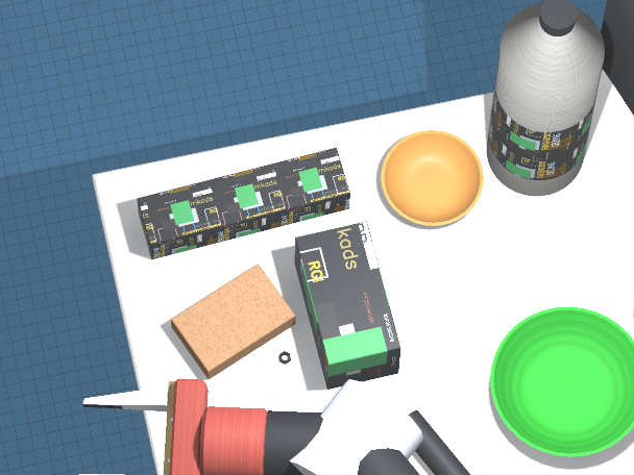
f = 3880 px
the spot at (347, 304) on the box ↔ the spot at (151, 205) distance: 0.2 m
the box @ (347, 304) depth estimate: 3.4 m
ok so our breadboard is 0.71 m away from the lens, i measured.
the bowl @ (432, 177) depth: 3.5 m
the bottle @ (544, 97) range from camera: 3.3 m
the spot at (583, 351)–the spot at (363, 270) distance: 0.2 m
